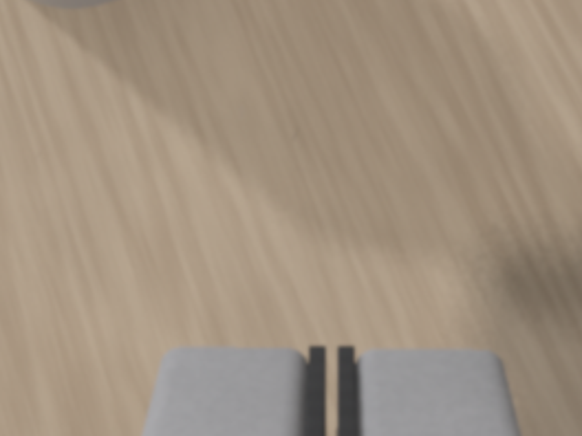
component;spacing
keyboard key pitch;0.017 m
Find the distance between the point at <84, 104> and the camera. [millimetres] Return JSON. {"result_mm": 292}
